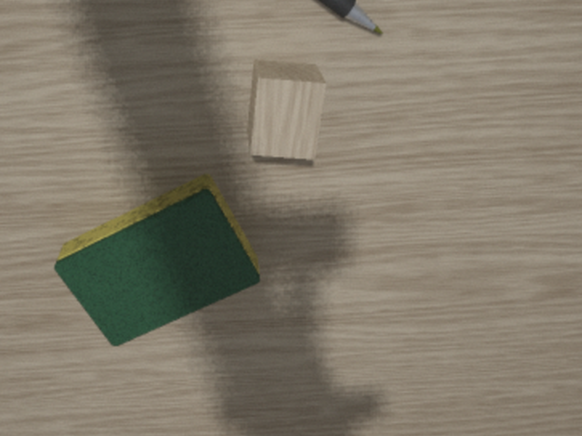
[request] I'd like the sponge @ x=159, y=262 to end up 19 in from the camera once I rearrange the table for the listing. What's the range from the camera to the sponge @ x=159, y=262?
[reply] 16 in.
